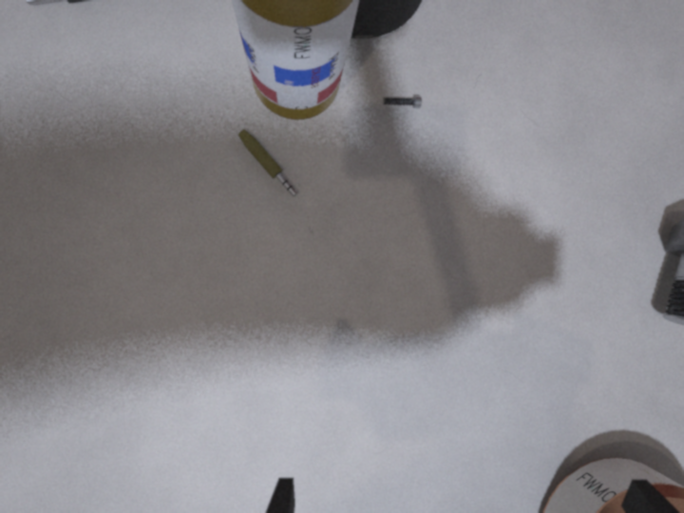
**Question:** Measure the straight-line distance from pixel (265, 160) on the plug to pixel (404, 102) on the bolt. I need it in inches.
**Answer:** ~3.1 inches

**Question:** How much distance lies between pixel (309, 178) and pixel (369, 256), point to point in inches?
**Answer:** ~2 inches

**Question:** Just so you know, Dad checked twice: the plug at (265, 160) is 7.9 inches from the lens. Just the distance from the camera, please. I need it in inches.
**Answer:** 7.9 inches

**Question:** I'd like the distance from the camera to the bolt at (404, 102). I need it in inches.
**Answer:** ~8.3 inches

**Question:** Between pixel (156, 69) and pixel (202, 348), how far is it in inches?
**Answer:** ~5.6 inches

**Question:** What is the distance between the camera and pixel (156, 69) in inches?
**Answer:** ~8 inches

